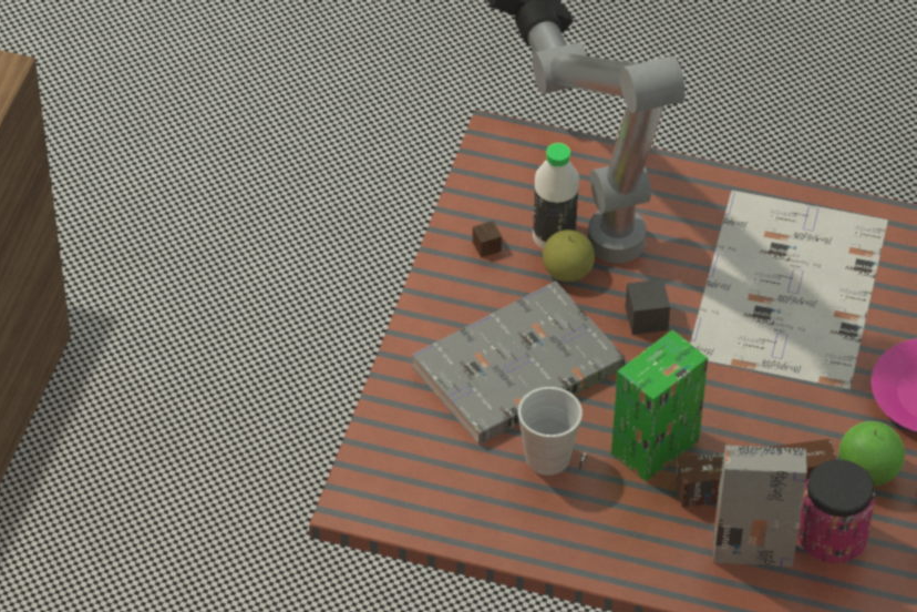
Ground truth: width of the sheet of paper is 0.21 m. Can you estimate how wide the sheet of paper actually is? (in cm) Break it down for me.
True size = 21.0 cm, as given
Answer: 21.0 cm
